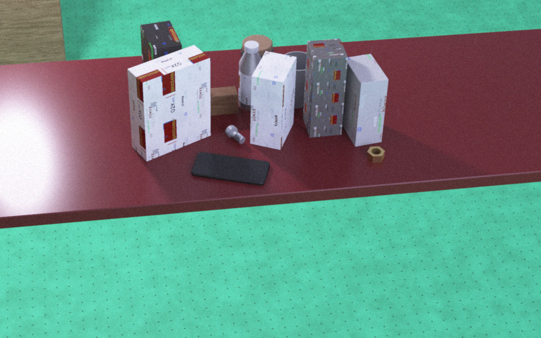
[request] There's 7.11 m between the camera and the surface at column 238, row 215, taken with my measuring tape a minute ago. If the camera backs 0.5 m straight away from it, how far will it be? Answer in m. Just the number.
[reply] 7.61
